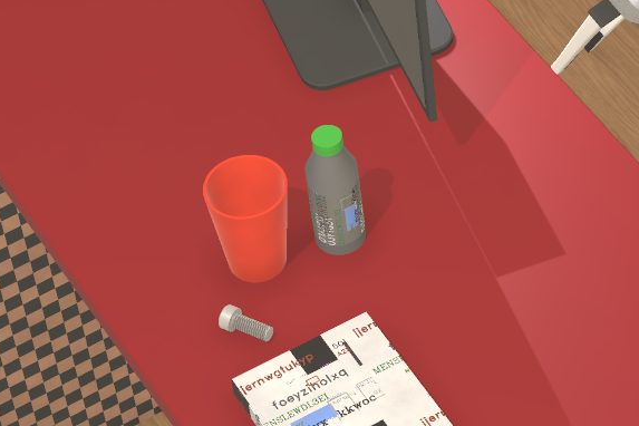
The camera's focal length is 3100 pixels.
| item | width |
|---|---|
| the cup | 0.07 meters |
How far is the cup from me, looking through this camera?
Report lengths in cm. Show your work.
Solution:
Physical size = 7.0 cm (your figure)
Opposite edges: (212, 218), (286, 218)
Apparent size = 286 − 212 = 74 px
Depth = focal length × physical size / apparent size = 3100 × 7.0 / 74 = 293.2 cm
